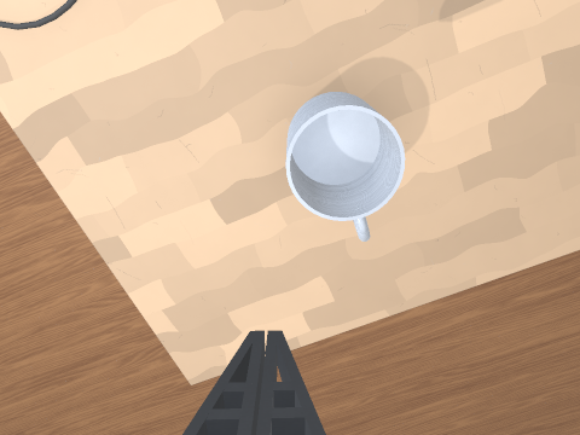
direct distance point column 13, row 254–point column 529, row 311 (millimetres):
1452
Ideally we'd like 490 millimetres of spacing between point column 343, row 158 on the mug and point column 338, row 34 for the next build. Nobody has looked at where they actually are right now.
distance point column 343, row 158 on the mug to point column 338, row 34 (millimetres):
107
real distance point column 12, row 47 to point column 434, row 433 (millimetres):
1536
